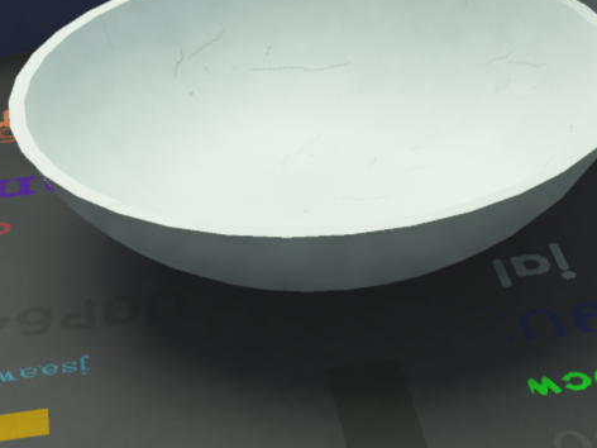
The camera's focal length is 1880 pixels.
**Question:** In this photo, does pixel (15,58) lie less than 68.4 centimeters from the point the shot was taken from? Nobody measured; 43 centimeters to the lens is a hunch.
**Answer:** yes

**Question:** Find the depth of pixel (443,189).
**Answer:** 38.6 centimeters

